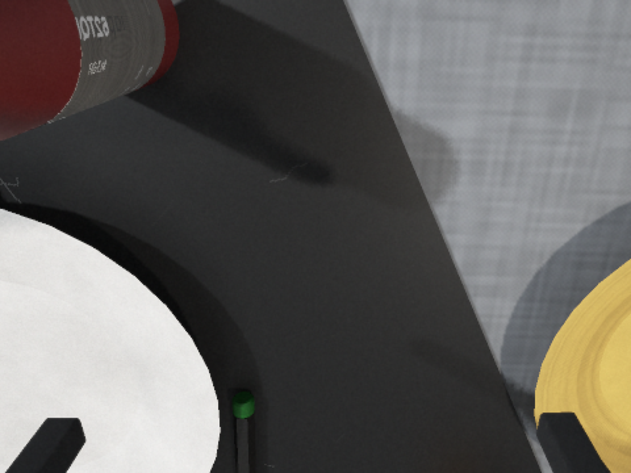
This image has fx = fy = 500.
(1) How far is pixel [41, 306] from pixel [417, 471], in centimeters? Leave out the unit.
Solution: 19.9
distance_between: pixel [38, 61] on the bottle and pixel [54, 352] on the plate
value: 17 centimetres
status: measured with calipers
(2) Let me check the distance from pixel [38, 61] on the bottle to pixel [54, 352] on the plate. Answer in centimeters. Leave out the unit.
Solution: 17
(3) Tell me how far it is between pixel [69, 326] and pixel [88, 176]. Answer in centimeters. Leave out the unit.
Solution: 7
